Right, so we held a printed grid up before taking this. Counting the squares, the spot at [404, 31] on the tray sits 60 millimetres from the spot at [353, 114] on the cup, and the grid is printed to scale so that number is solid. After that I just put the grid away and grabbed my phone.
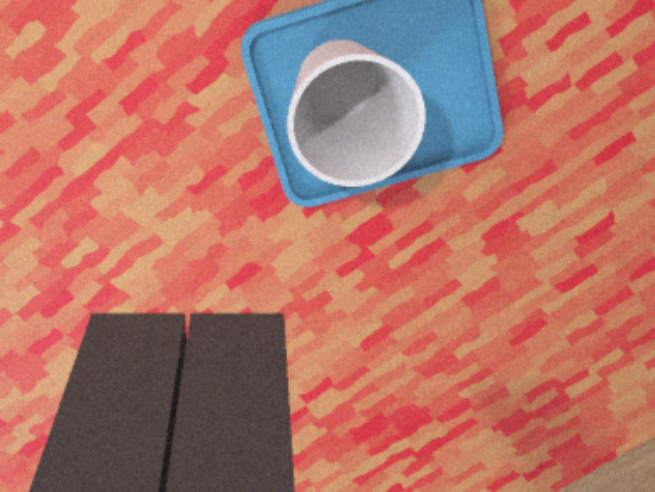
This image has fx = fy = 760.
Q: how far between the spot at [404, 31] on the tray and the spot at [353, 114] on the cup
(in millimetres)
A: 60 millimetres
